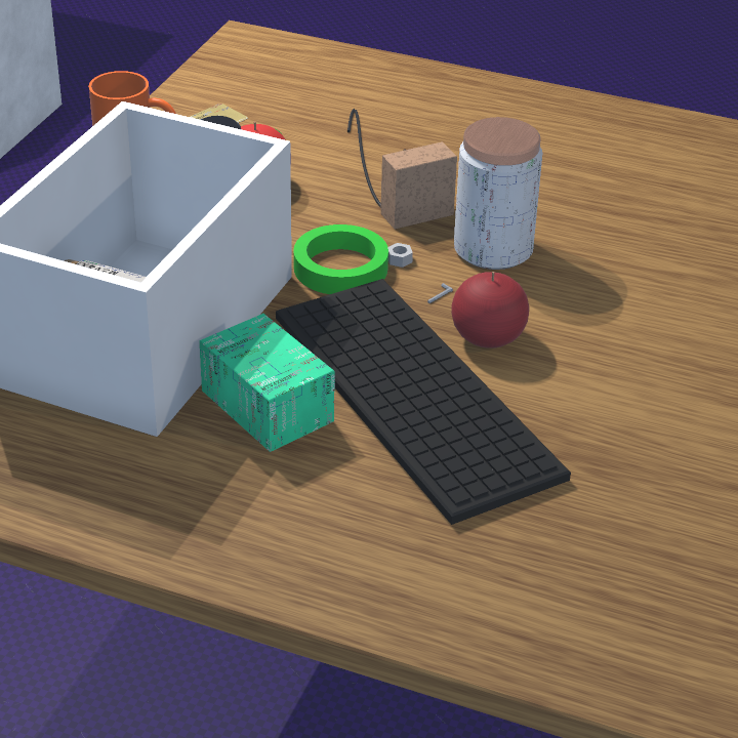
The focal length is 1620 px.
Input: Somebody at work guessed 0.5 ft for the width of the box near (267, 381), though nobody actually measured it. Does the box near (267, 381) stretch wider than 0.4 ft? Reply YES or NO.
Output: NO
